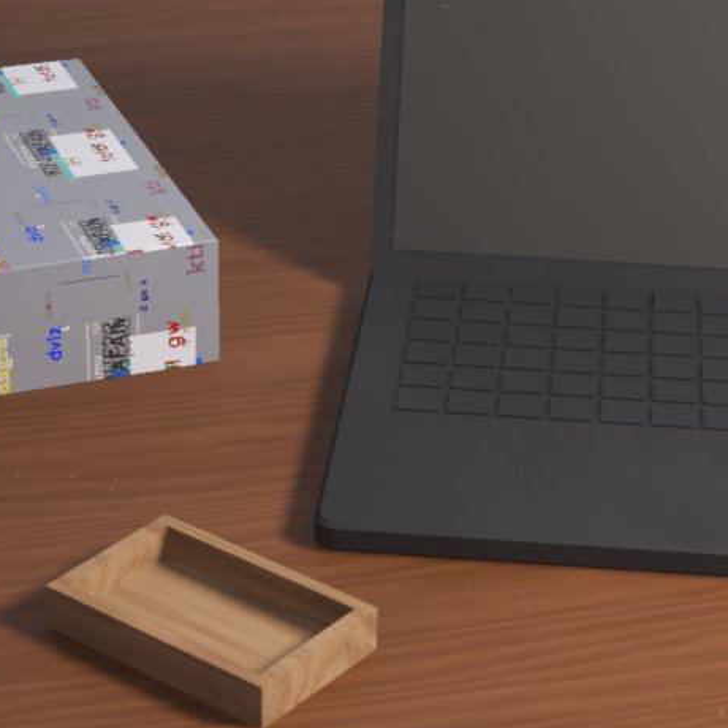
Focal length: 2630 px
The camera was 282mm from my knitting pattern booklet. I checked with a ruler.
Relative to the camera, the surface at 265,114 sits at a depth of 1262mm.
